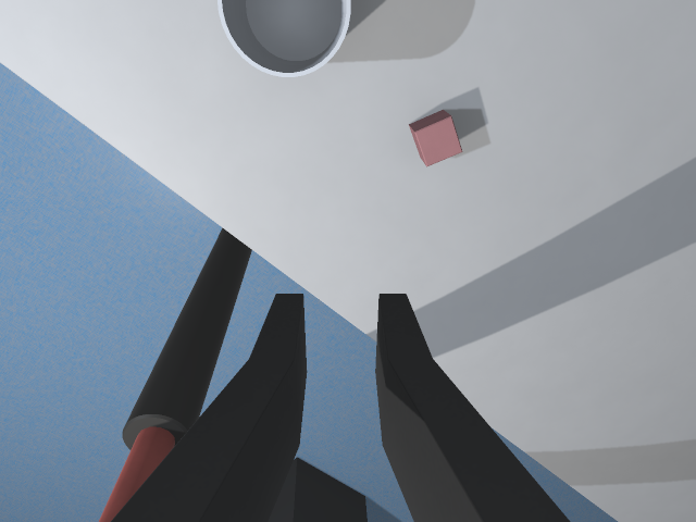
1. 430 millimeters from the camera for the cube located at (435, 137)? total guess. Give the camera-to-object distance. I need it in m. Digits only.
0.427
